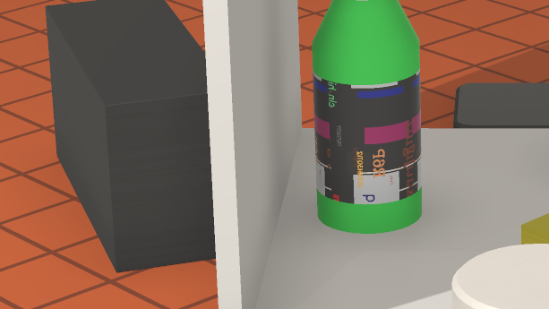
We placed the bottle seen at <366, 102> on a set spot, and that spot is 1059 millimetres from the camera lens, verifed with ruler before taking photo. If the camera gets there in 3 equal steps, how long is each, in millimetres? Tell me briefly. Going by the figure you gave, it's 353 millimetres.
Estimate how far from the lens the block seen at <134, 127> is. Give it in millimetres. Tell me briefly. The block seen at <134, 127> sits 1053 millimetres from the camera.
